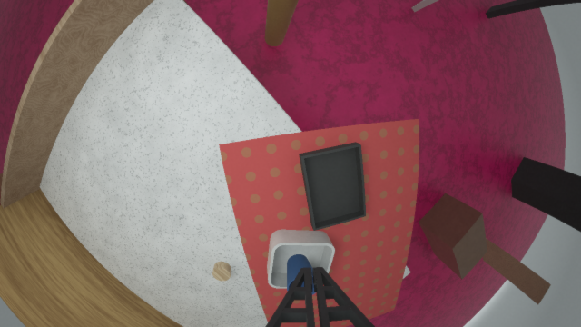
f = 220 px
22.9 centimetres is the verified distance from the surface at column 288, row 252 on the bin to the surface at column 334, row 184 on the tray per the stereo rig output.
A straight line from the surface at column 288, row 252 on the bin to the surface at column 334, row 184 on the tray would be 22.9 centimetres long.
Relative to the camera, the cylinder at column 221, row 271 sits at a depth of 53.4 centimetres.
